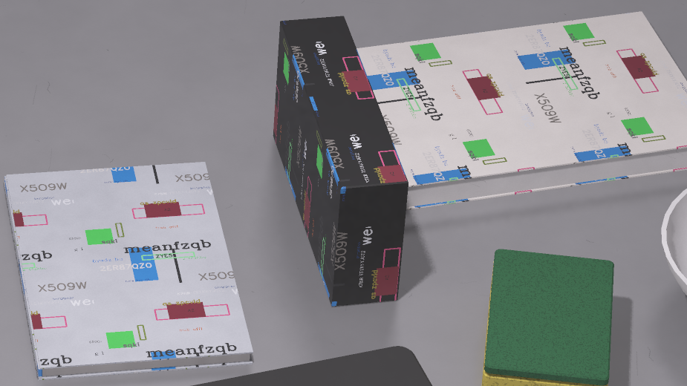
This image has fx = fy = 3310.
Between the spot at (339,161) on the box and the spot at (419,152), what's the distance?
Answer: About 14 cm.
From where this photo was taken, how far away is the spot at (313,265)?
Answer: About 202 cm.
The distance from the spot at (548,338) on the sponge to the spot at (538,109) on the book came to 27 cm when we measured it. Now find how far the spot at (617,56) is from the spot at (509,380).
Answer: About 38 cm.
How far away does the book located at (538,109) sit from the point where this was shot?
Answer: About 230 cm.
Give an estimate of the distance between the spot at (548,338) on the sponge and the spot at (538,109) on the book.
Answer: 27 cm.
